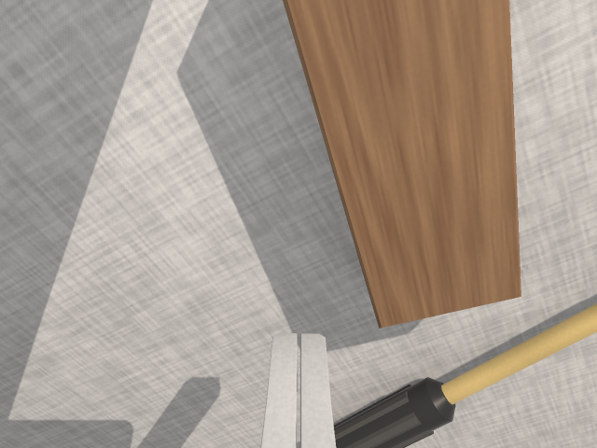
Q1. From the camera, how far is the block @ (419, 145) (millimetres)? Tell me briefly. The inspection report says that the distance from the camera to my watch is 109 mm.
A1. 76 mm, roughly.

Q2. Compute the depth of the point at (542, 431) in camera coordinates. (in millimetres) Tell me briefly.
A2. 156 mm or so.

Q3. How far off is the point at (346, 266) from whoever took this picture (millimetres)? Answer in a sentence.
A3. That's 114 mm.

